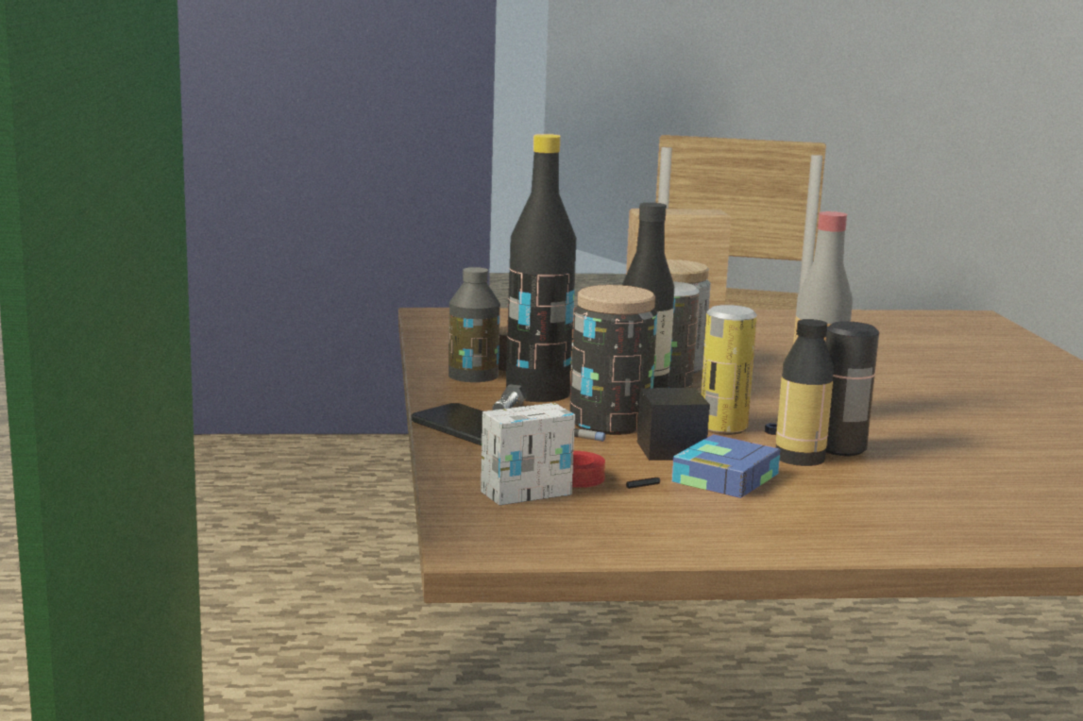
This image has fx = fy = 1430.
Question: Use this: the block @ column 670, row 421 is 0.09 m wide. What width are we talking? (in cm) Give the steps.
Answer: Actual size ≈ 9.0 cm (your figure)
So the width is 9.0 cm.
